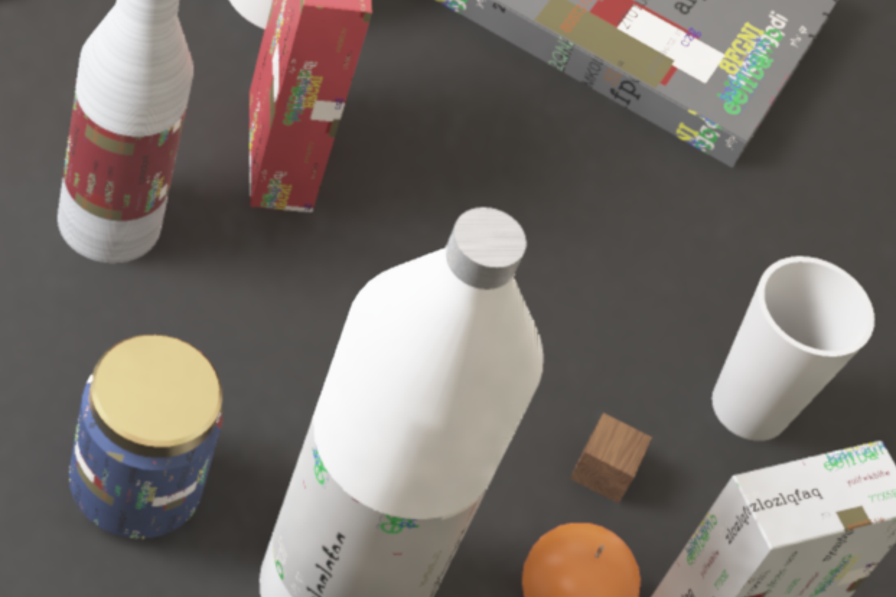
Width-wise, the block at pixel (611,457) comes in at 0.031m.
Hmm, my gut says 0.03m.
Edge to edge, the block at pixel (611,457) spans 0.031m.
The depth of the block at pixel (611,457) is 1.14m.
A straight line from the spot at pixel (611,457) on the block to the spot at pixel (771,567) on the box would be 0.174m long.
